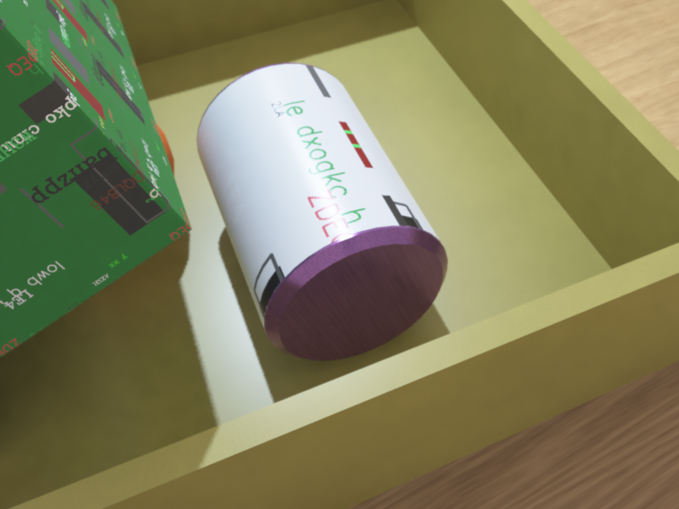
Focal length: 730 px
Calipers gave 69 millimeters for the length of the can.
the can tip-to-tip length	69 millimeters.
